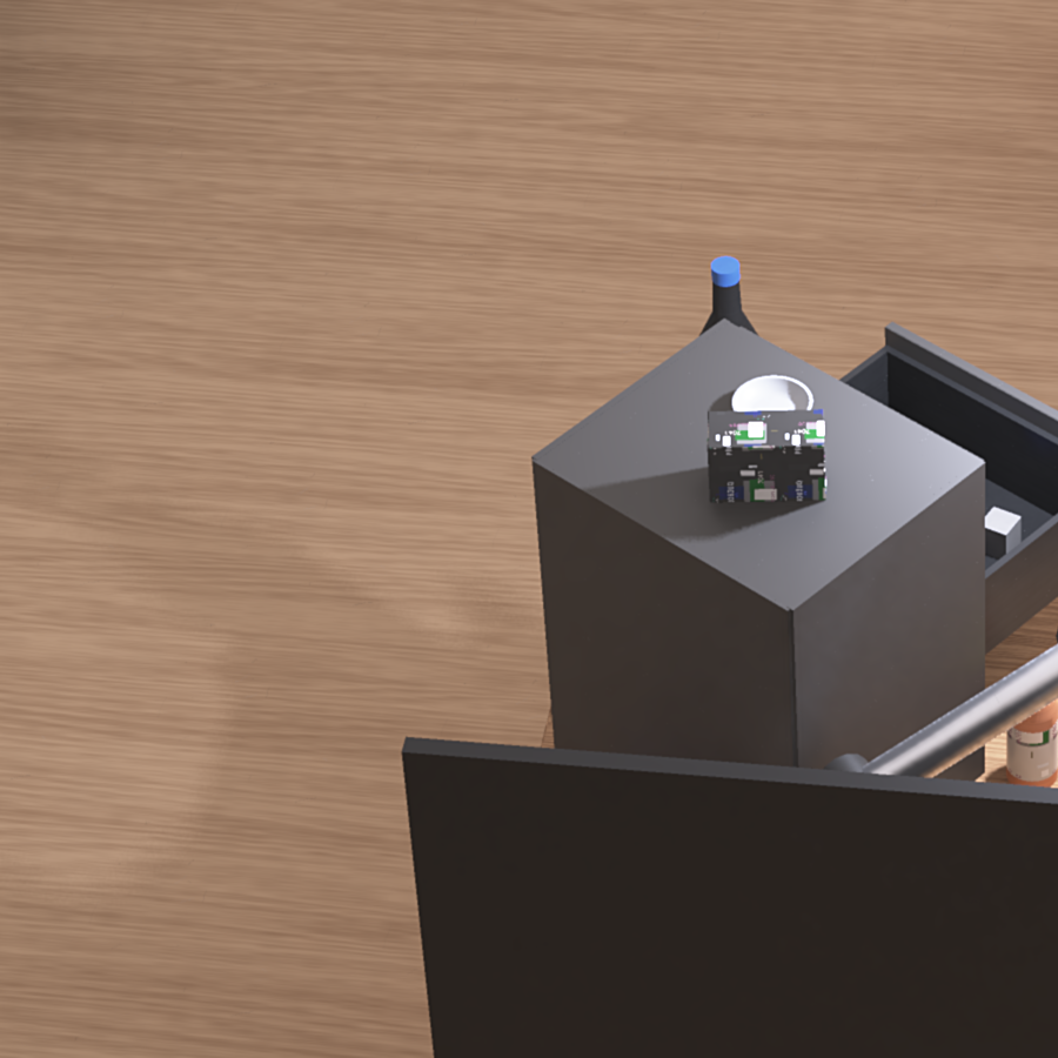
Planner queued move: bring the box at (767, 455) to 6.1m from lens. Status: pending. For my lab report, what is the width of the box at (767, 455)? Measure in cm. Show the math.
Distance from the camera ≈ 487.8 cm
Opposite edges: (708, 457), (824, 454)
Span in pixels = √((824 − 708)² + (457 − 454)²) = 116 px
Focal length ≈ 5090 px
Actual span = distance from the camera × span in pixels ÷ focal length = 487.8 × 116 ÷ 5090 = 11.1 cm
